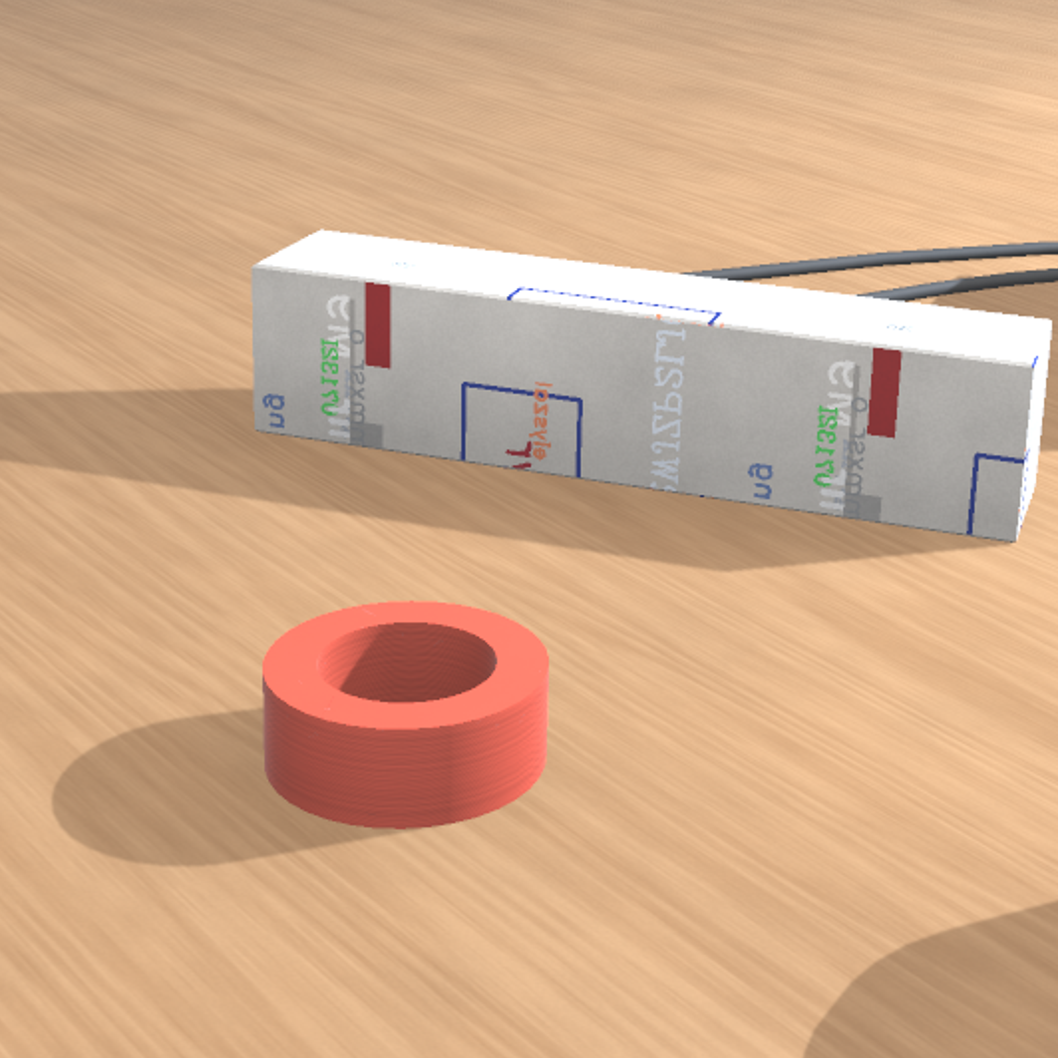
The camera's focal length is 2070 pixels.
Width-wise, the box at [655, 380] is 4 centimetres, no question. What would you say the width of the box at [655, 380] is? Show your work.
Physical size: about 4.0 cm, as given
There's nothing to calculate: the width is 4.0 cm.
